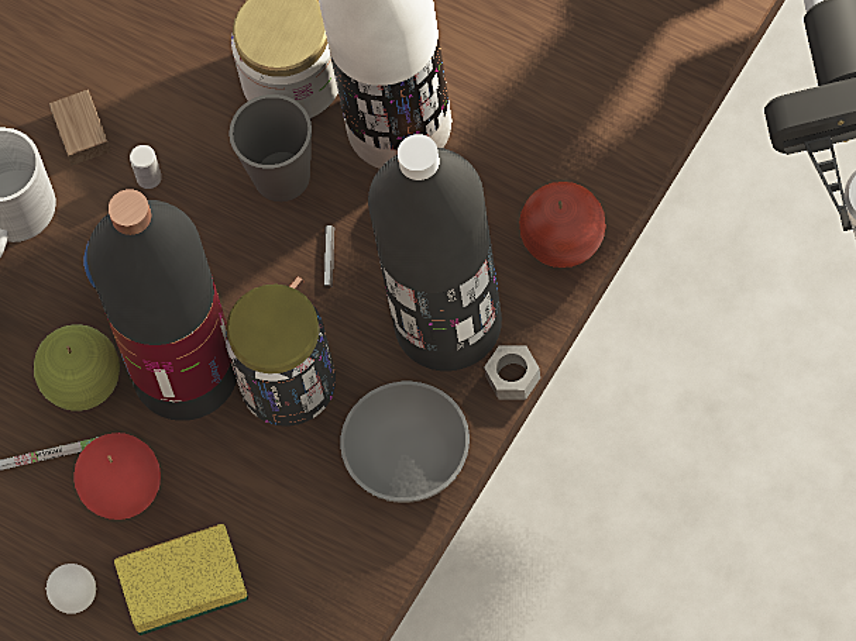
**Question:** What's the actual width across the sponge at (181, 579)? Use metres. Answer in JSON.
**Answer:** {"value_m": 0.07}

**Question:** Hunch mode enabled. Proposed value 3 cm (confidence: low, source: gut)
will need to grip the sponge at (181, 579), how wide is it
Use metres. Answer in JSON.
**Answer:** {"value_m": 0.07}

